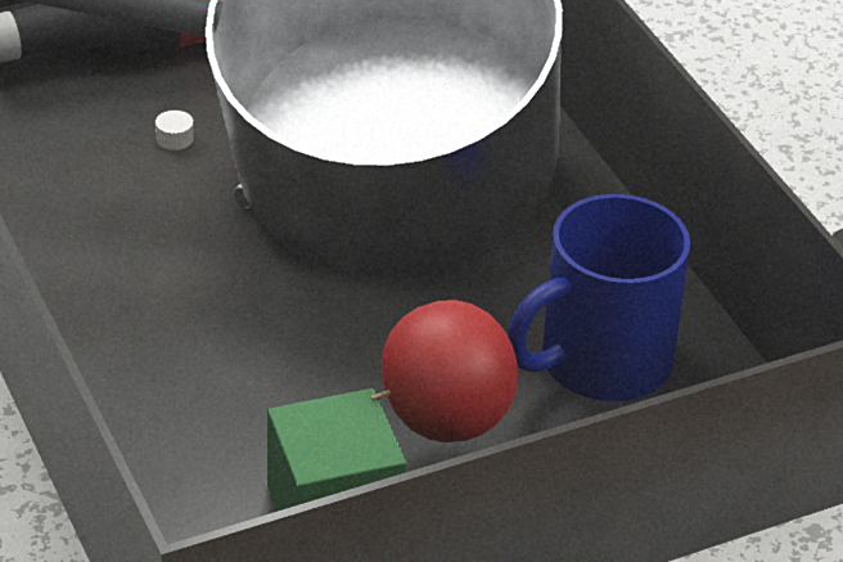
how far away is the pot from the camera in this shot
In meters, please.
1.53 m
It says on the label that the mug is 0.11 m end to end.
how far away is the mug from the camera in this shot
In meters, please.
1.3 m
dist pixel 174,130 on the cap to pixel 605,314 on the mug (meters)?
0.32 m
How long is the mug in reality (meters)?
0.11 m
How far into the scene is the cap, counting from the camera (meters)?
1.48 m
